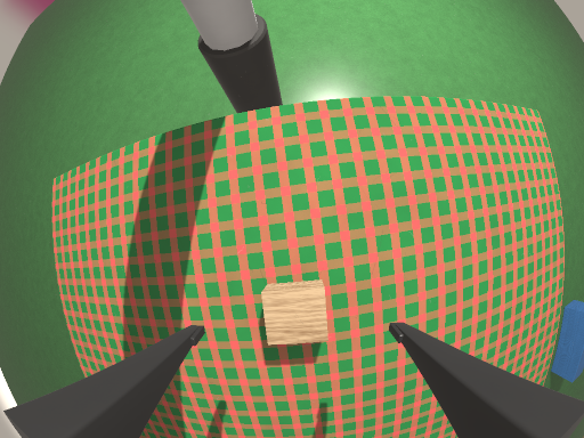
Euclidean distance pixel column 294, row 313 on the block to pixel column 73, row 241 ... 327 millimeters
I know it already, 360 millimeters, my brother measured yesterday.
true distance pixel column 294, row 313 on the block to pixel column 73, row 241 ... 360 millimeters
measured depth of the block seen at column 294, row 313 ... 209 millimeters
